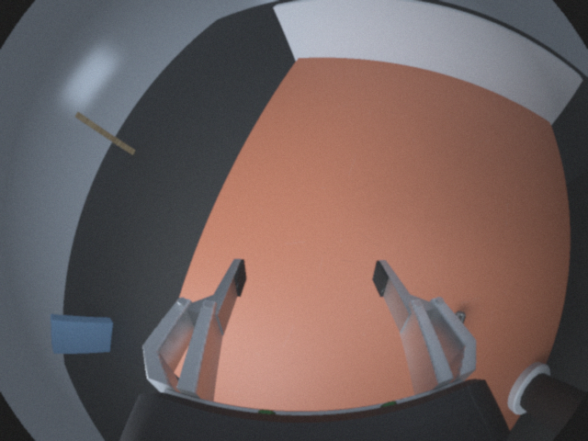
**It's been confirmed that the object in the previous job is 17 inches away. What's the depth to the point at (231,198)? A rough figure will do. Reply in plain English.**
About 14 inches.

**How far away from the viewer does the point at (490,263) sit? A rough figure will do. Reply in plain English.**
About 8 inches from the camera.

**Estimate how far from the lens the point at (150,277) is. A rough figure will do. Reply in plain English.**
About 53 inches.

